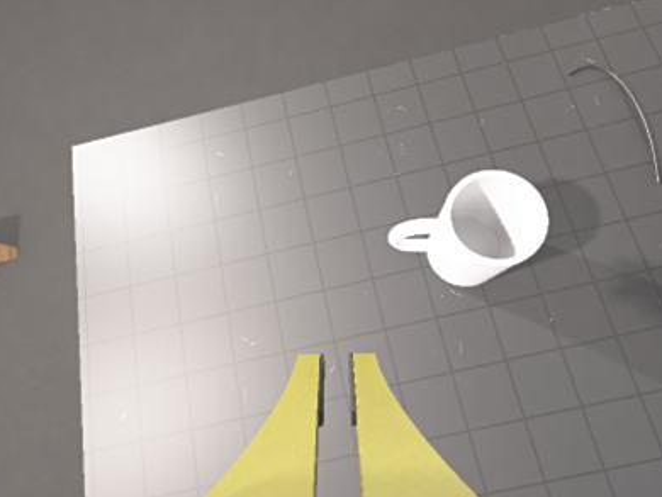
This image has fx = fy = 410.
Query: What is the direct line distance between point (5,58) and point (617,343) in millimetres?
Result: 2116 millimetres.
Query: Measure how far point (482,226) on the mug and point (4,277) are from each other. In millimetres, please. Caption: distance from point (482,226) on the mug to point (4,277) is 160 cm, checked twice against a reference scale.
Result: 1600 millimetres.
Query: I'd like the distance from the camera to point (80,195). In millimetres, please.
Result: 444 millimetres.
